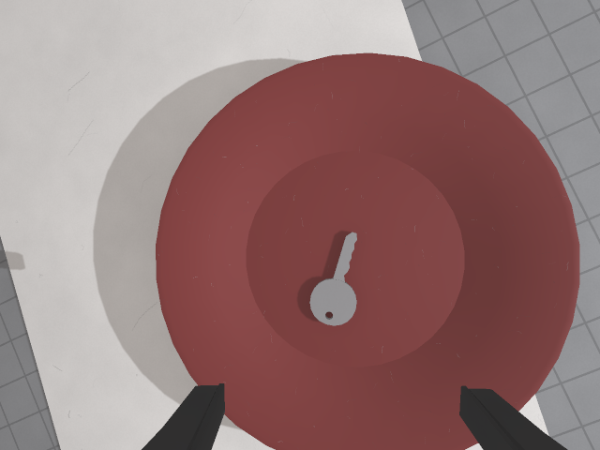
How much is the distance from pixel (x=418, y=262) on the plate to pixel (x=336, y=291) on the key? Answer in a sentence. Measured point to point, pixel (x=418, y=262) on the plate and pixel (x=336, y=291) on the key are 4.4 cm apart.
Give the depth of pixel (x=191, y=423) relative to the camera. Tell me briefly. The camera is separated from pixel (x=191, y=423) by 7.1 cm.
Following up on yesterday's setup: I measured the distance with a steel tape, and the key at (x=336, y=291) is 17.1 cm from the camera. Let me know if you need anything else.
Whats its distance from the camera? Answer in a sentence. The key at (x=336, y=291) has a depth from the camera of 17.1 cm.
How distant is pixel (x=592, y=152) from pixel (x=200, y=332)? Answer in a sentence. Taking depth into account, pixel (x=200, y=332) and pixel (x=592, y=152) are 21.4 cm apart.
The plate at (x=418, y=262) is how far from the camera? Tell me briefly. The plate at (x=418, y=262) sits 16.9 cm from the camera.
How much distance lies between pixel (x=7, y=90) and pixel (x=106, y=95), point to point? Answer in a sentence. Measured in 3D, the distance from pixel (x=7, y=90) to pixel (x=106, y=95) is 6.4 cm.
